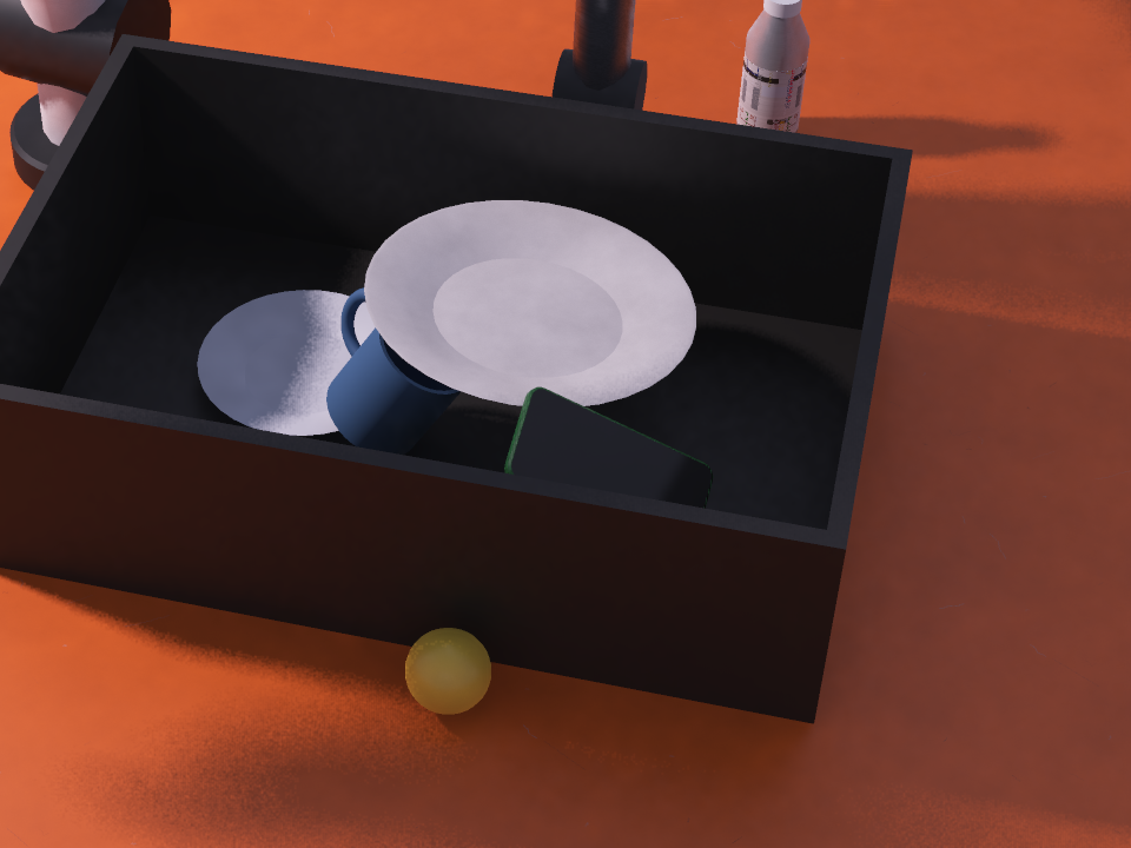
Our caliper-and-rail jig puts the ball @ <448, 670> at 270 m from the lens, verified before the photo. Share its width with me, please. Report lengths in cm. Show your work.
270 m can't be right, so I'll go by the picture.
Depth ≈ 157.7 cm
Endpoints: (405, 671), (490, 671)
Size in pixels = 490 − 405 = 85 px
Focal length ≈ 2430 px
Actual size = depth × size in pixels ÷ focal length = 157.7 × 85 ÷ 2430 = 5.5 cm
